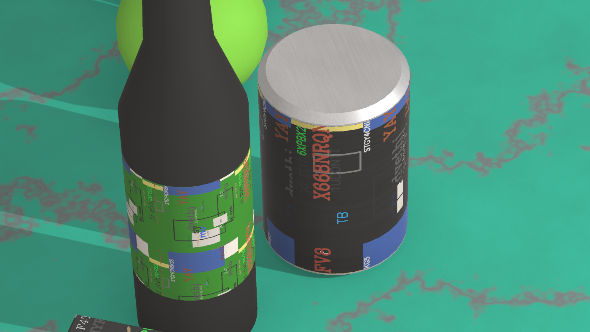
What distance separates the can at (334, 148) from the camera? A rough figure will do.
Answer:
113 cm
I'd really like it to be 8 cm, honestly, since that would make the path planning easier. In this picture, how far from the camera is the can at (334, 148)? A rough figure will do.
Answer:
113 cm
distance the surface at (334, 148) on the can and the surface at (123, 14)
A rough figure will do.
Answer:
19 cm
